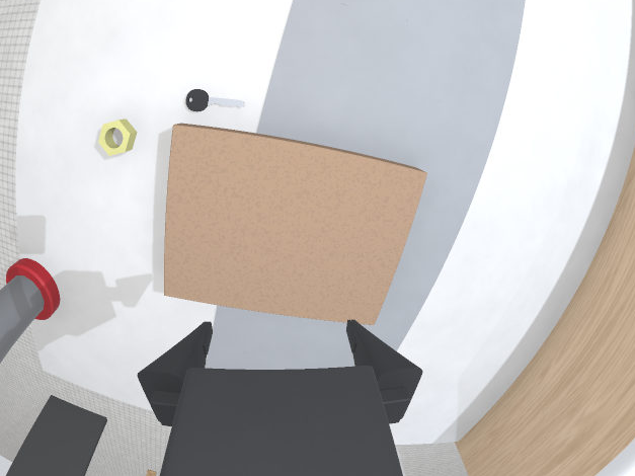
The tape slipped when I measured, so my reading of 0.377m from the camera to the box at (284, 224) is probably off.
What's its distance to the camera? 0.29m
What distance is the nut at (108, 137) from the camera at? 0.251m
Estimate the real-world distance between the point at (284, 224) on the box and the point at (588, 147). 0.439m
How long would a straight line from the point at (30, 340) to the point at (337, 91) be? 2.04m
